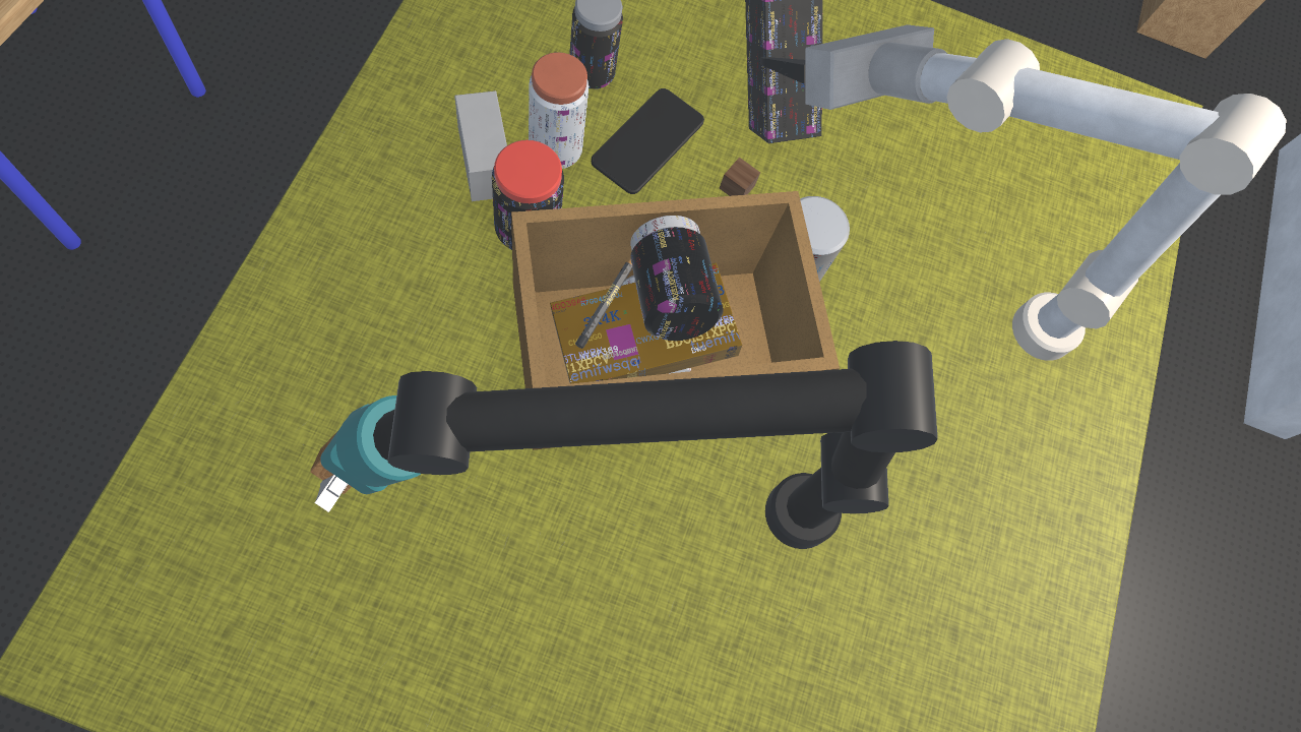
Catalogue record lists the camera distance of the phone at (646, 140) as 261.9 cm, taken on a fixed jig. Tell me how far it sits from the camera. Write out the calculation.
Distance from the camera = 261.9 cm (given)
Answer: 261.9 cm
